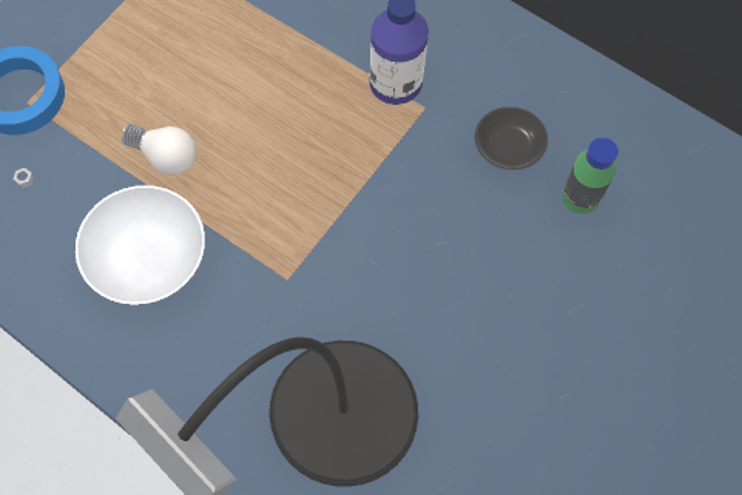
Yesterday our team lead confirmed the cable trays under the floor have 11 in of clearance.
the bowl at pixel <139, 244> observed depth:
43 in
